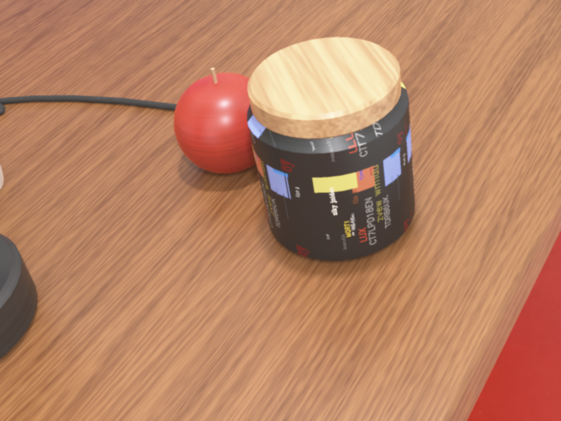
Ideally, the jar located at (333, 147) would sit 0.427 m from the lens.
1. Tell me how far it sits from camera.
0.416 m.
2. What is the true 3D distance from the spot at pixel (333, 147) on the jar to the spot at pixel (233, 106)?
0.117 m.
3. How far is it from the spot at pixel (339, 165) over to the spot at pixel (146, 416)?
0.159 m.
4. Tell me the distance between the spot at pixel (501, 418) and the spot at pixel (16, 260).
0.833 m.
